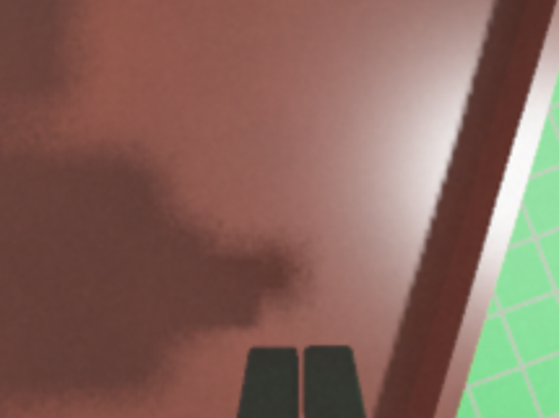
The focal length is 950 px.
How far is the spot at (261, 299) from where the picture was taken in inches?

Somewhere near 8.7 in.

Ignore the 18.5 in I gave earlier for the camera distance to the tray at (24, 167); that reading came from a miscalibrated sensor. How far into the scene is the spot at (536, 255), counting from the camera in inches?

Roughly 8.7 in from the viewpoint.

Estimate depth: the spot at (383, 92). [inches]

8.5 in or so.

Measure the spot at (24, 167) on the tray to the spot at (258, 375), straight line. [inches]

Close to 4.1 in.

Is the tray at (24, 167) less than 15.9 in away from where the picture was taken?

Yes

